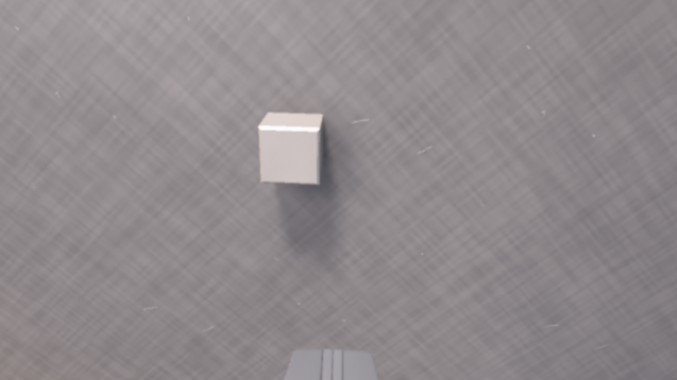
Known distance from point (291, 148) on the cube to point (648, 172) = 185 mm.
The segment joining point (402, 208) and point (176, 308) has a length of 149 mm.
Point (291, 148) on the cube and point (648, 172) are 185 mm apart.
